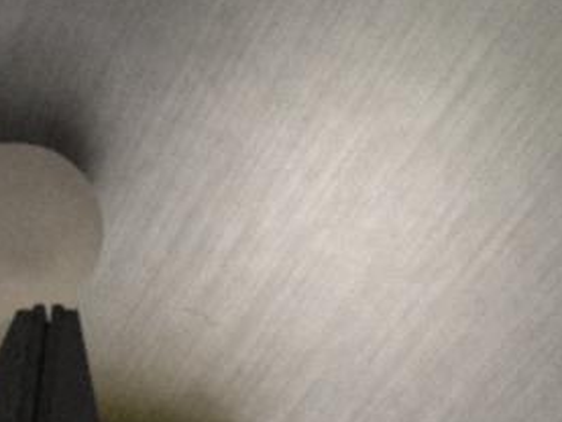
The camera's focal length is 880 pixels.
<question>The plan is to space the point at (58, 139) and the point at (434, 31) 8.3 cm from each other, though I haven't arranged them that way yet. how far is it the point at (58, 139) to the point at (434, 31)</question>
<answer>6.6 cm</answer>
